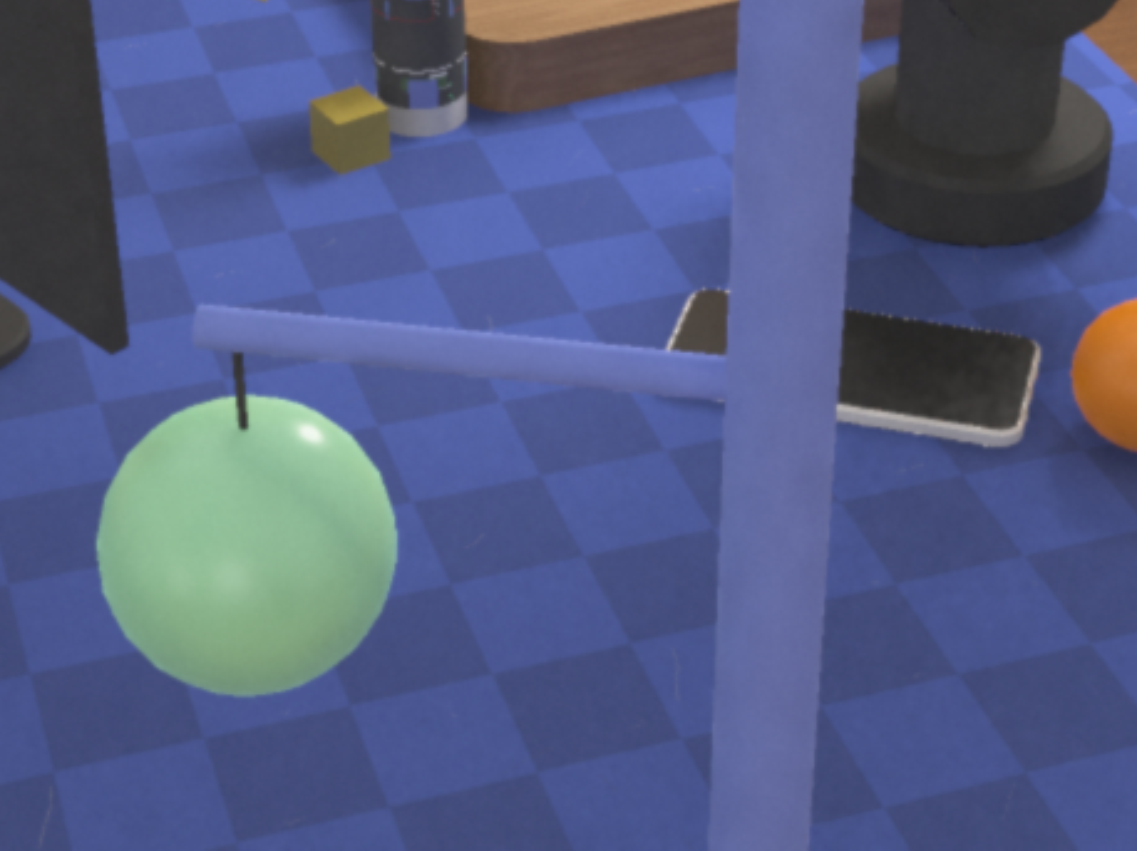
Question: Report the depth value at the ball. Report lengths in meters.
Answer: 0.557 meters

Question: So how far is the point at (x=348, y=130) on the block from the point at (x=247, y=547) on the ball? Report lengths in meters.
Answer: 0.685 meters

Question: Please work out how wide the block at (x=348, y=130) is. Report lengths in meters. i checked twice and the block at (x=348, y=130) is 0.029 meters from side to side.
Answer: 0.029 meters

